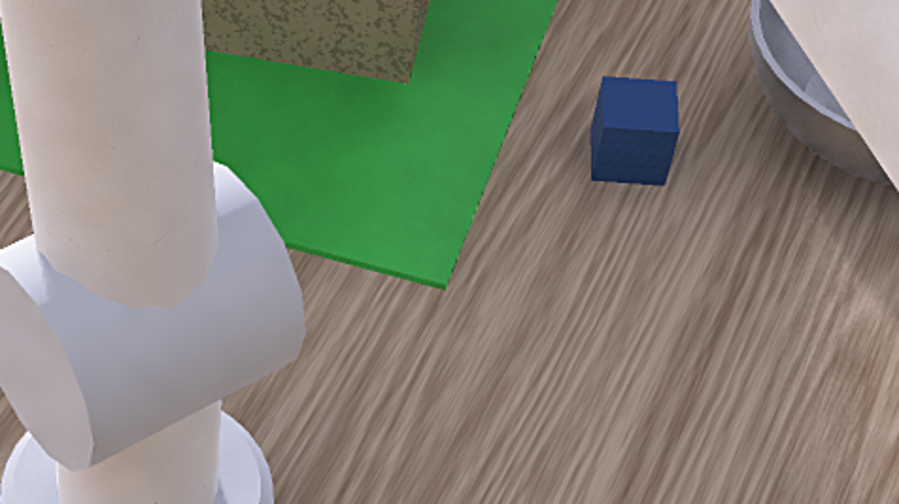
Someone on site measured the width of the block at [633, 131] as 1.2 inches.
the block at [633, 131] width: 1.2 inches
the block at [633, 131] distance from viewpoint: 29.8 inches
